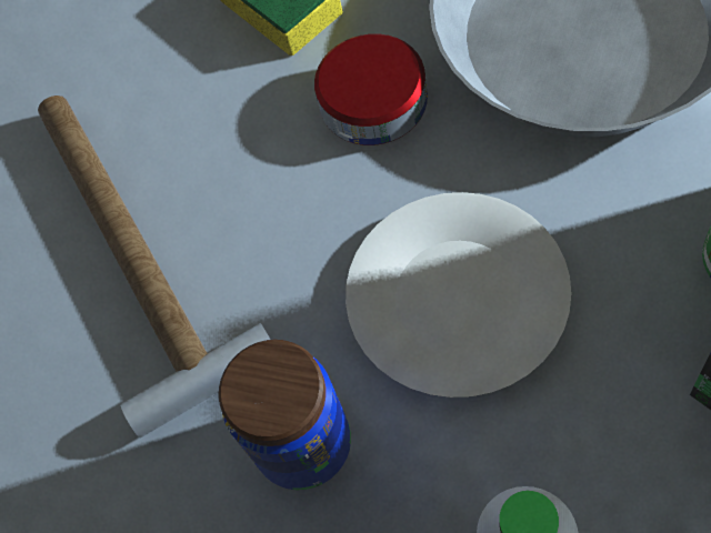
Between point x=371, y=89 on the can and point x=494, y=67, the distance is 10 cm.
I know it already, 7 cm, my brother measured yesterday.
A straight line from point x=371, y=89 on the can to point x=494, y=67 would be 7 cm long.
